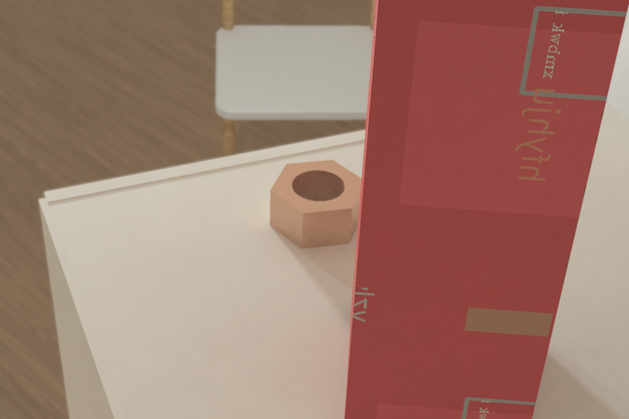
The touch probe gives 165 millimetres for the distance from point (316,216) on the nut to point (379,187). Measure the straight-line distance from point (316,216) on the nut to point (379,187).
165 millimetres

